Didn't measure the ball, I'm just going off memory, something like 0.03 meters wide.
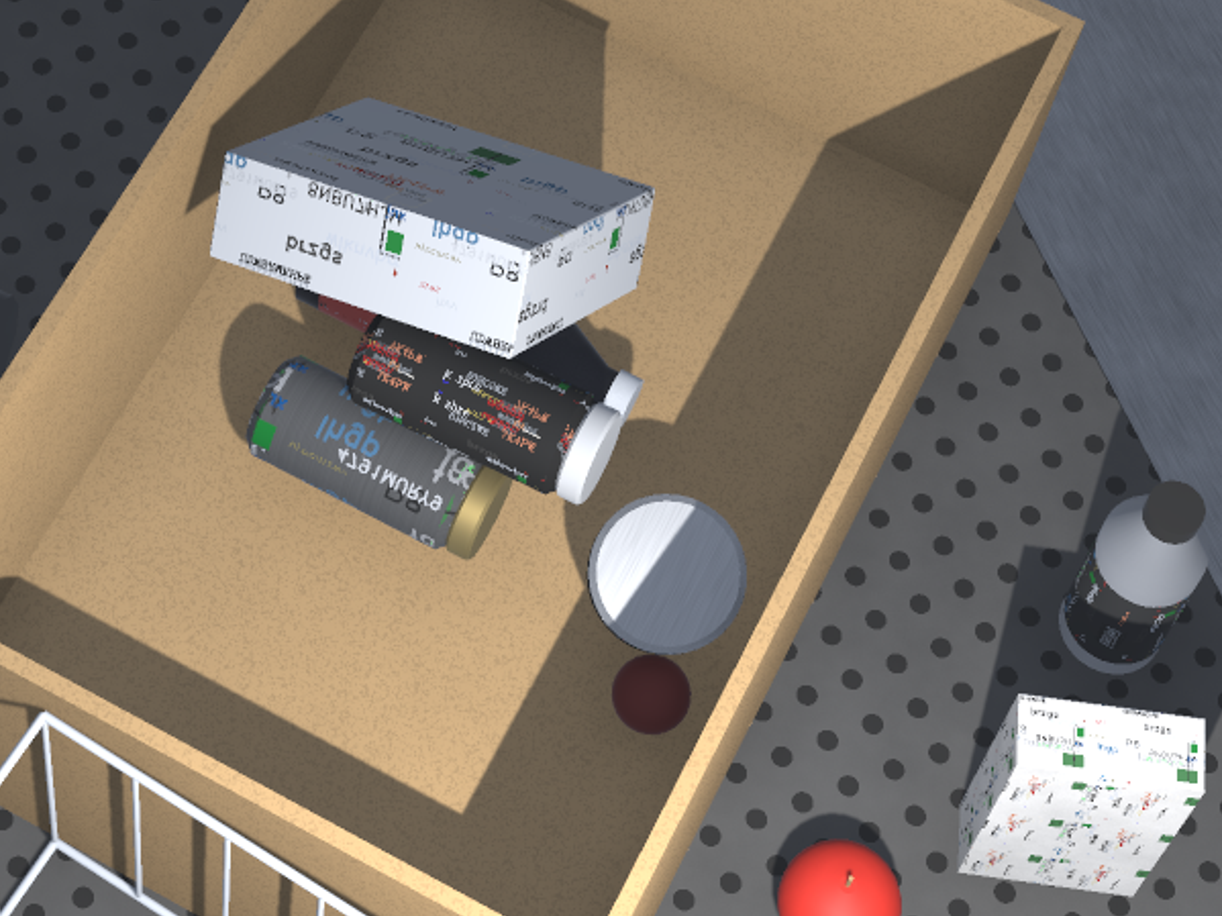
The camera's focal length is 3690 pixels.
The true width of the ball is 0.04 meters.
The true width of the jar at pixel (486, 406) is 0.06 meters.
